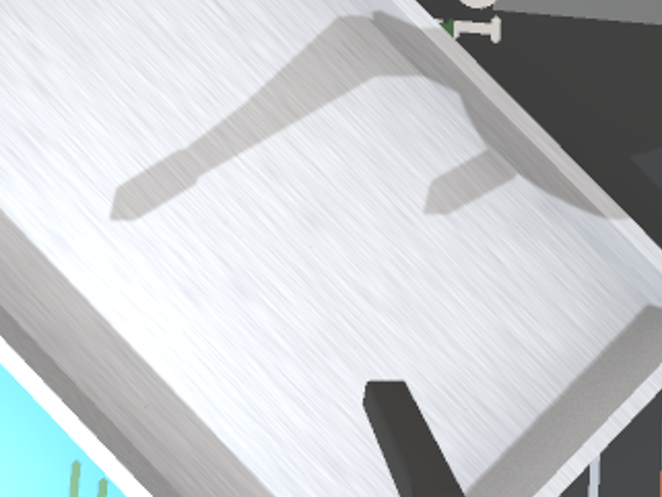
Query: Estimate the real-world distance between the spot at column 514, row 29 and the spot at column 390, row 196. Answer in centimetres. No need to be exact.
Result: 7
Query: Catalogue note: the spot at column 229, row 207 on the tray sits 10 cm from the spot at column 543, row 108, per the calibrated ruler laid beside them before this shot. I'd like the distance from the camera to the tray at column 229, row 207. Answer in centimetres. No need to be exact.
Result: 16
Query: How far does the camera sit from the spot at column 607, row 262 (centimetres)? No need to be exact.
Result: 19
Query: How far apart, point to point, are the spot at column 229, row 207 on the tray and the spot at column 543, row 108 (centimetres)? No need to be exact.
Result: 10
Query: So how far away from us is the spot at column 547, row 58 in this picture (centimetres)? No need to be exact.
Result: 19
